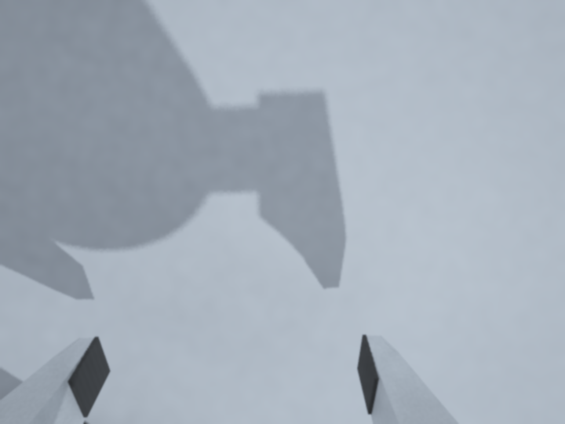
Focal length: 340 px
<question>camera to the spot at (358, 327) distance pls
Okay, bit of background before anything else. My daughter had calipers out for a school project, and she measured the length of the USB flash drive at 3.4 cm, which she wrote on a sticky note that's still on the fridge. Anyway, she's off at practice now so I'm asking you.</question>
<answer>14.4 cm from the camera.</answer>
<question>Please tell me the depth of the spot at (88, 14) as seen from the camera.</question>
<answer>About 8.2 cm.</answer>
